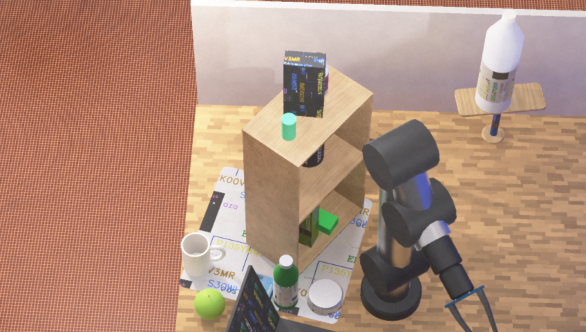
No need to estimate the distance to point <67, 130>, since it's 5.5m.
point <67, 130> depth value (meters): 5.5
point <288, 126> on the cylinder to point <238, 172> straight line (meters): 0.68
